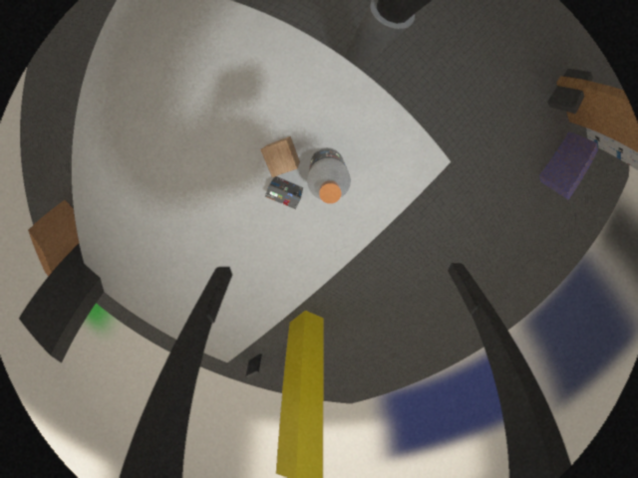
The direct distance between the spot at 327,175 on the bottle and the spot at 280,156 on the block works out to 12 cm.
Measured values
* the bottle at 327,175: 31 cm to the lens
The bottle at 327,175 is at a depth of 31 cm.
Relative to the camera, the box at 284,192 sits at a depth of 42 cm.
